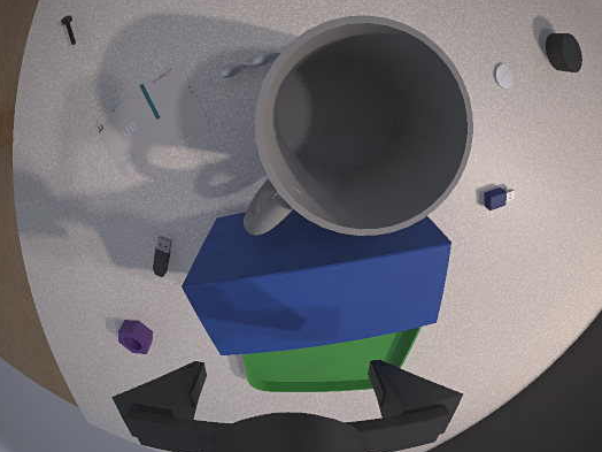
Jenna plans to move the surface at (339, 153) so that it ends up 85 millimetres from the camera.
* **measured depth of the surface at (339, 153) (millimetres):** 183
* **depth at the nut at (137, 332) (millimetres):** 247
